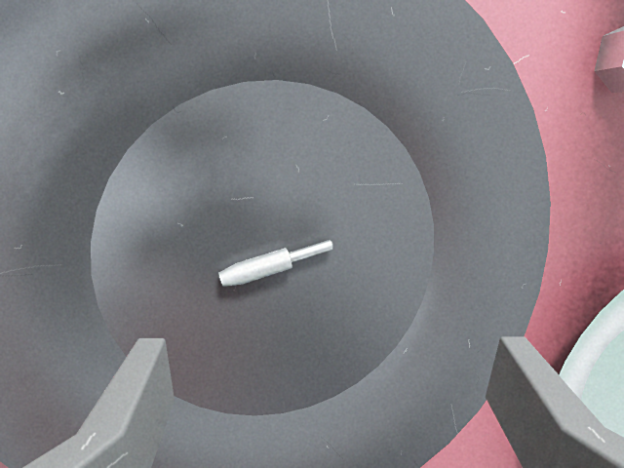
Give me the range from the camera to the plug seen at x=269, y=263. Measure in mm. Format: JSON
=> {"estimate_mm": 158}
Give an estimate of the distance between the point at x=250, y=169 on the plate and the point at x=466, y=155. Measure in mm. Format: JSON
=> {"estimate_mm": 87}
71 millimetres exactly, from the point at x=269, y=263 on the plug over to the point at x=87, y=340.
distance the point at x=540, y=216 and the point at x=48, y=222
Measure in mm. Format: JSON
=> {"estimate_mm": 191}
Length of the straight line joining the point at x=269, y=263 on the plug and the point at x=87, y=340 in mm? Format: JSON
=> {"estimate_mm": 71}
